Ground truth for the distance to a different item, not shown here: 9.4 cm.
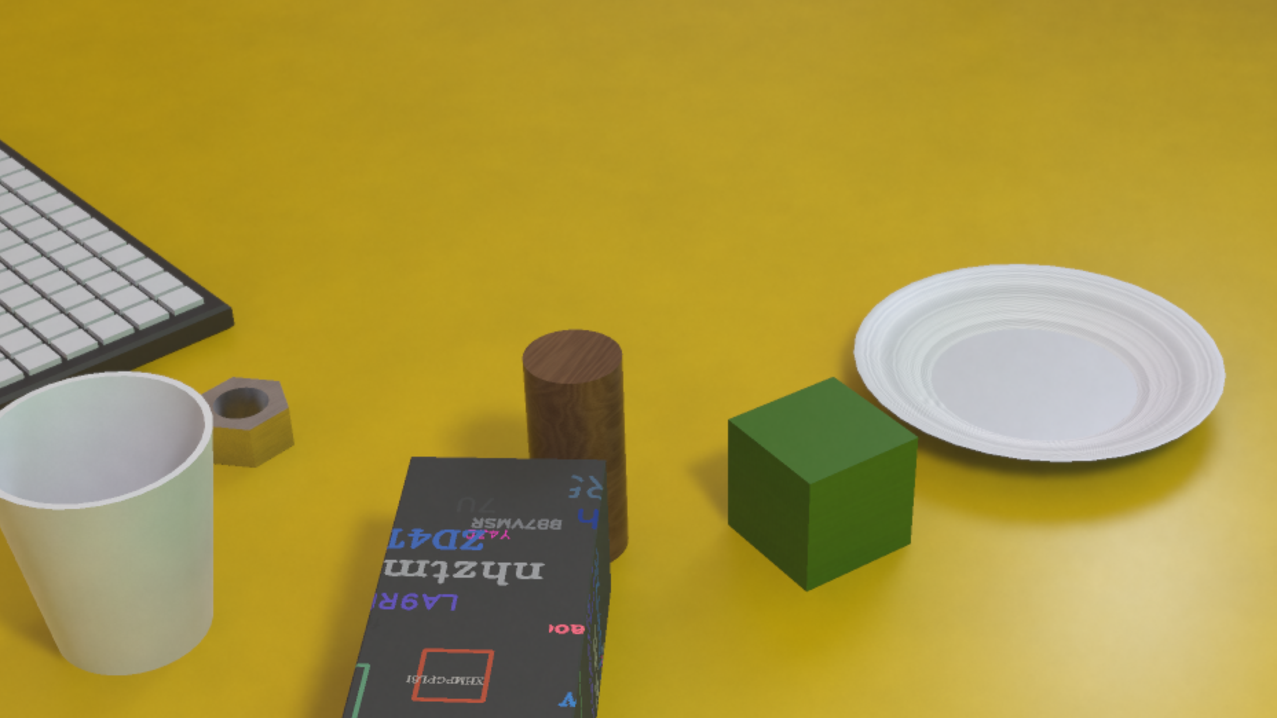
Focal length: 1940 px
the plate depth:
88 cm
